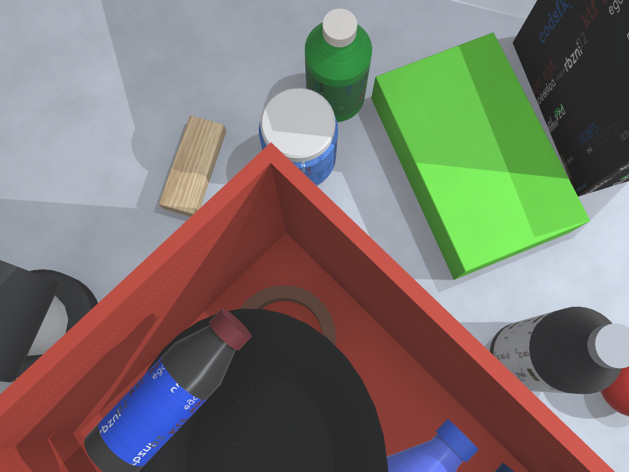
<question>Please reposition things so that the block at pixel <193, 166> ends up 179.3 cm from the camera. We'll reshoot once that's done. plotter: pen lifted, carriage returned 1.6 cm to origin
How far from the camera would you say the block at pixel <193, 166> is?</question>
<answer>approx. 65.4 cm</answer>
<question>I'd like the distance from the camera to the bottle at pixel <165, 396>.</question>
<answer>approx. 44 cm</answer>
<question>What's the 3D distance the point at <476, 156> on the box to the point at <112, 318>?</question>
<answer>approx. 37.4 cm</answer>
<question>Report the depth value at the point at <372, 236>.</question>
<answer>approx. 65.6 cm</answer>
